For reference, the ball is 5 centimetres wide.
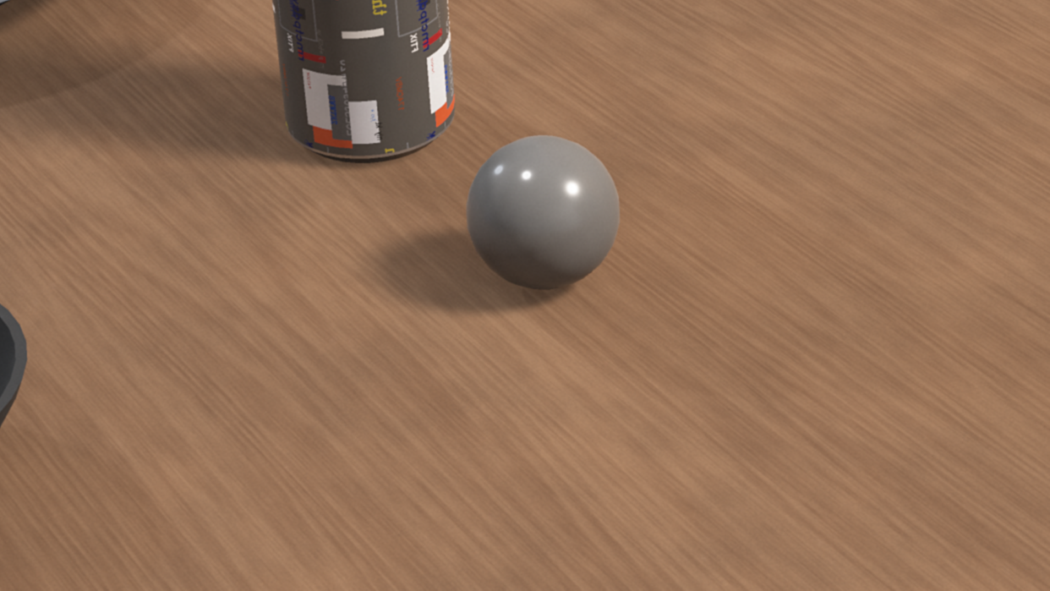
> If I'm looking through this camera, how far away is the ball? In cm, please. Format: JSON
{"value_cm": 82.2}
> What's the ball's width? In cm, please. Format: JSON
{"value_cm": 5}
